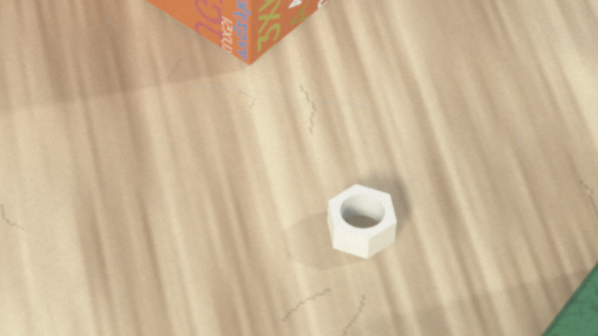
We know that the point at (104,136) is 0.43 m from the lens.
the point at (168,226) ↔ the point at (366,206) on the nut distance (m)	0.04
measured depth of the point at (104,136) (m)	0.43
